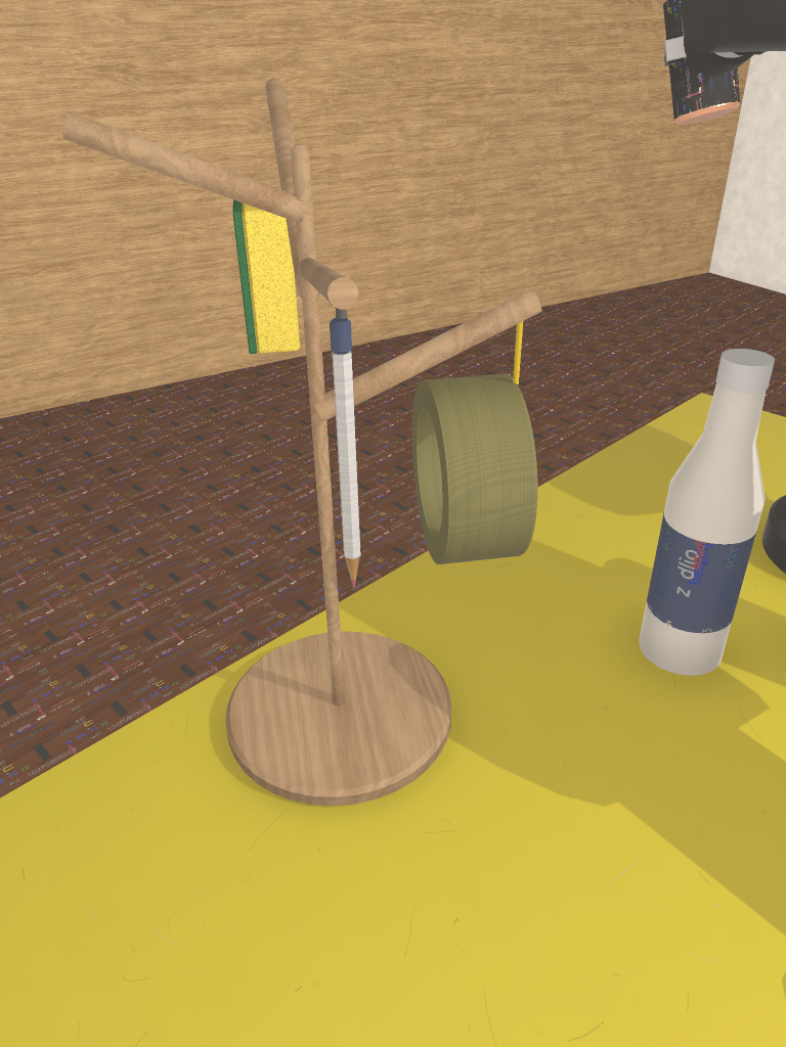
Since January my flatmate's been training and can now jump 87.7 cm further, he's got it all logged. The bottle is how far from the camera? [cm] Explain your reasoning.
Physical span ≈ 23.4 cm
Opposite edges: (669, 670), (755, 349)
Apparent span = √((755 - 669)² + (670 - 349)²) = 332 px
Focal length ≈ 790 px
Distance from the camera = focal length · physical span / apparent span = 790 · 23.4 / 332 = 55.7 cm
